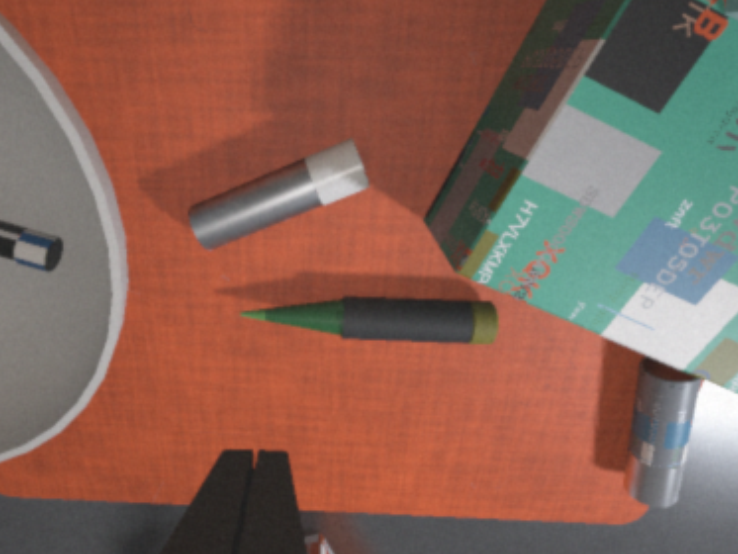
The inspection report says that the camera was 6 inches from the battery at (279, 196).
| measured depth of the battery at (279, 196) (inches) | 6 |
